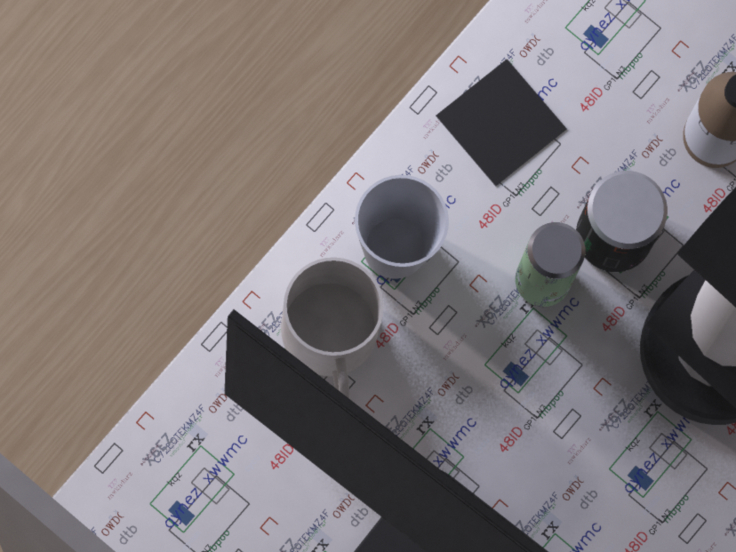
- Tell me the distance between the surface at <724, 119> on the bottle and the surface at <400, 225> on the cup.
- about 1.1 feet
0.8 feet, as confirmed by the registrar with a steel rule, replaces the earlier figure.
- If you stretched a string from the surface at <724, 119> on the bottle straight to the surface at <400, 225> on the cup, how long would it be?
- 0.8 feet
